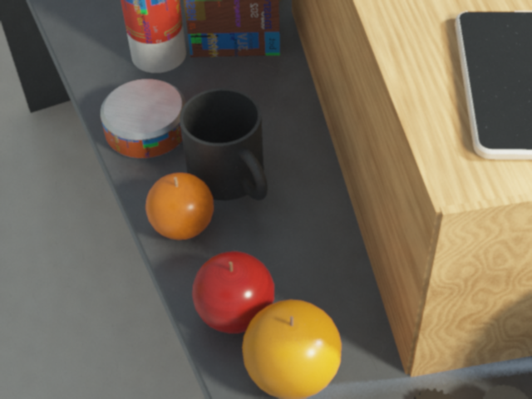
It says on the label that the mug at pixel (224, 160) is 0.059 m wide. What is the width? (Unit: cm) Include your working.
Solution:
Real size = 5.9 cm (from the question)
There's nothing to calculate: the width is 5.9 cm.
